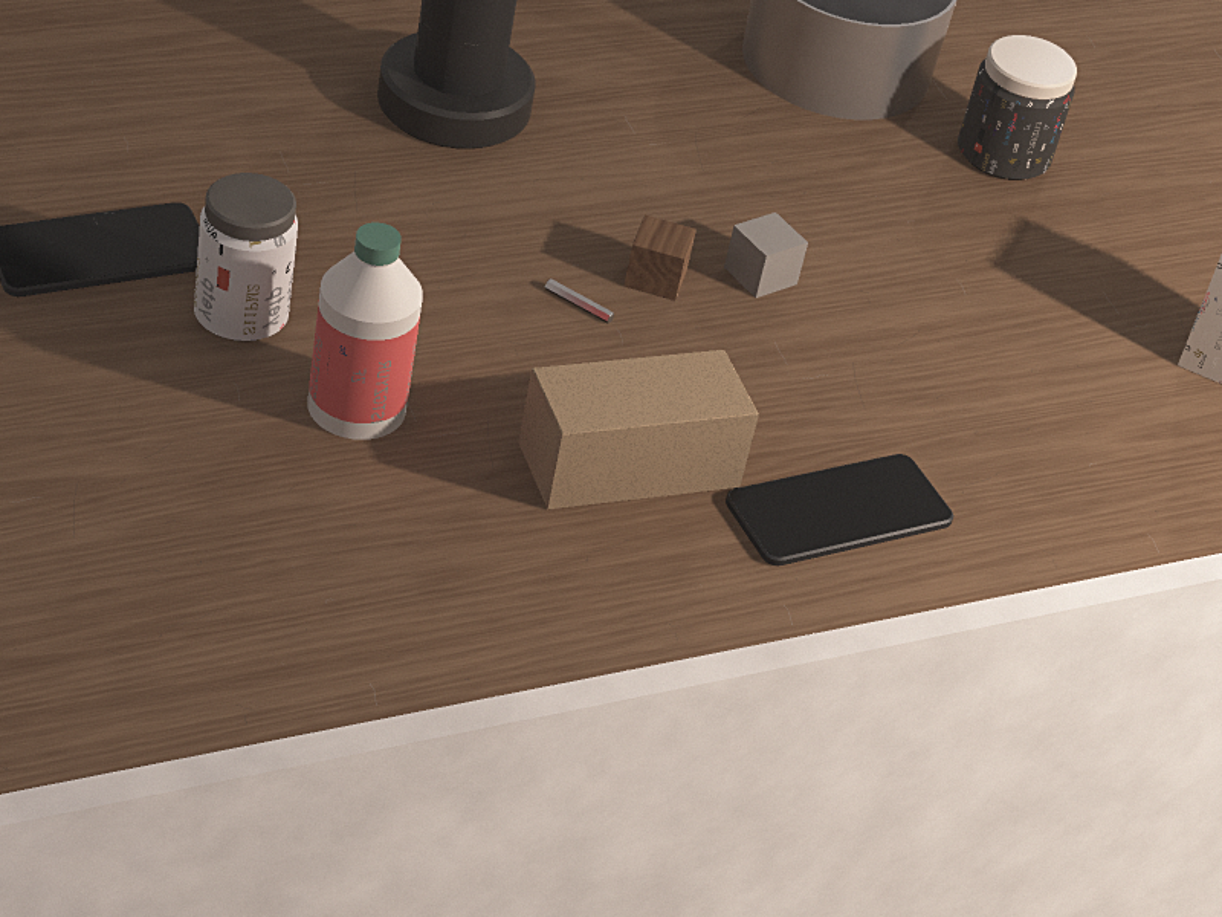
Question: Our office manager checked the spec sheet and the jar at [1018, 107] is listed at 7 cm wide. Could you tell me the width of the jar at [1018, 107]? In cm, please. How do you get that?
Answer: True size = 7.0 cm (from the question)
So the width is 7.0 cm.
